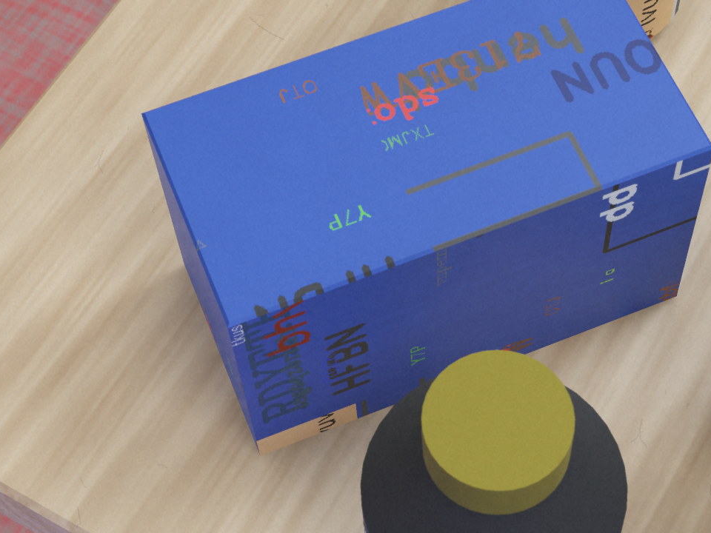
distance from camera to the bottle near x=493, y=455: 12.8 inches
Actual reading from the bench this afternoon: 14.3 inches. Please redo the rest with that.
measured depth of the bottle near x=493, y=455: 14.3 inches
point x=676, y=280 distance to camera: 20.3 inches
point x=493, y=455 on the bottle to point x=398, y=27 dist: 6.1 inches
